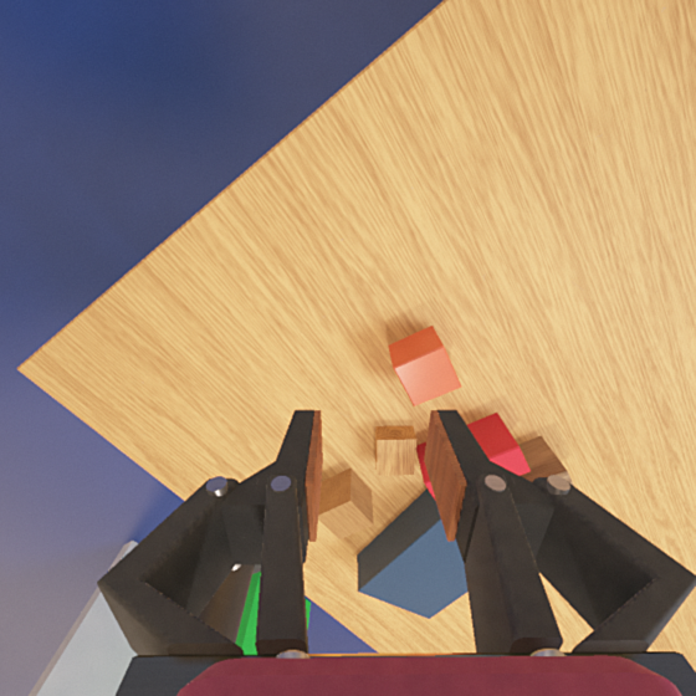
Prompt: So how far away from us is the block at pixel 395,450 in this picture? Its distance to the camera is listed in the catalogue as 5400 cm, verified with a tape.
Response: That 5400 cm doesn't fit this picture. I'd estimate 34.4 cm.

